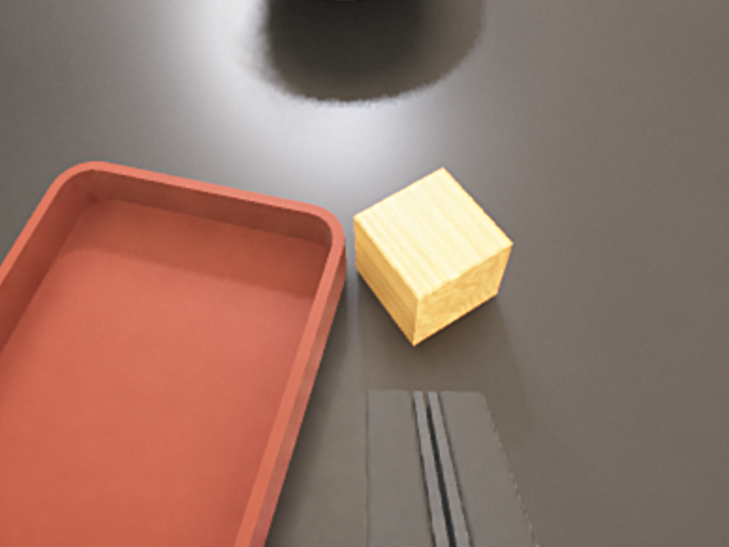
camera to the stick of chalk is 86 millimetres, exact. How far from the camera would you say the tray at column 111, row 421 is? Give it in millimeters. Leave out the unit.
338
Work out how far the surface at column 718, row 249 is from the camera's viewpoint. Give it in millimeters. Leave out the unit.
385
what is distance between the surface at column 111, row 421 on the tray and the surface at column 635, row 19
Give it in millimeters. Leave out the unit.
434
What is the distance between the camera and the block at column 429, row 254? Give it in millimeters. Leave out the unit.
322
